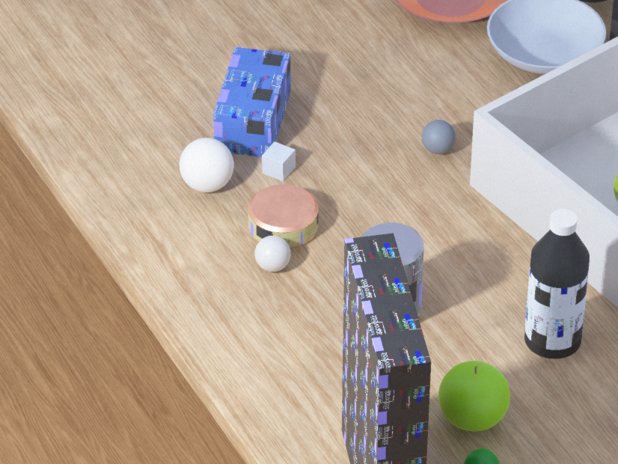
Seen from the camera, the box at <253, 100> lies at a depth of 3.35 m.
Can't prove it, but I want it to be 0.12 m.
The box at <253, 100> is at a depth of 3.35 m.
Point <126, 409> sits 3.92 m from the camera.
